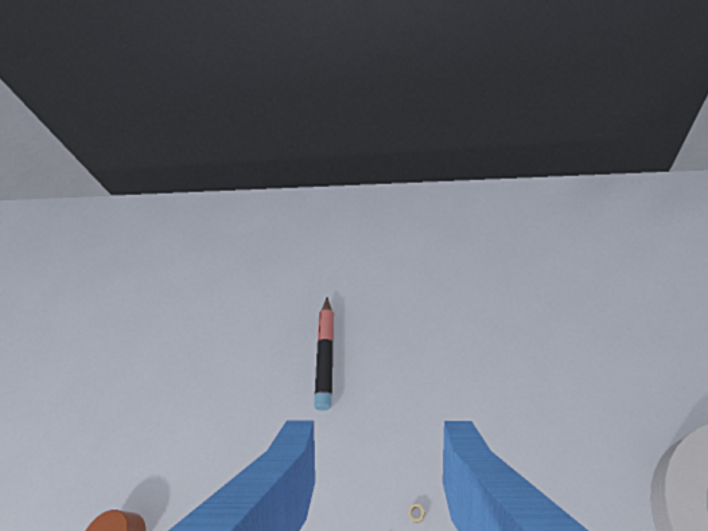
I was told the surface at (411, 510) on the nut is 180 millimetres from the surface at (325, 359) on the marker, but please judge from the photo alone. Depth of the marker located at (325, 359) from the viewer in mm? 328 millimetres
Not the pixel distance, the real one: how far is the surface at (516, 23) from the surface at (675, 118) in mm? 266 millimetres
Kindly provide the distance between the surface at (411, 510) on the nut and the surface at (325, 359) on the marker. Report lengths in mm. 126 millimetres
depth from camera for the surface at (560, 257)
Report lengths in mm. 350 millimetres
